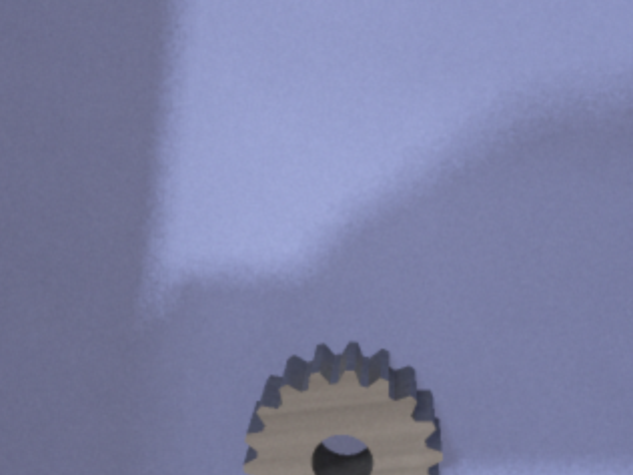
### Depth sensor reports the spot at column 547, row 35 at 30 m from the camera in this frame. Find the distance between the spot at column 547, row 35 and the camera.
That 30 m doesn't fit this picture. I'd estimate 0.124 m.

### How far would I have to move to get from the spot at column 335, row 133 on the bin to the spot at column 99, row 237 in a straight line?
Approx. 0.035 m.

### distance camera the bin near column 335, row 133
Approx. 0.129 m.

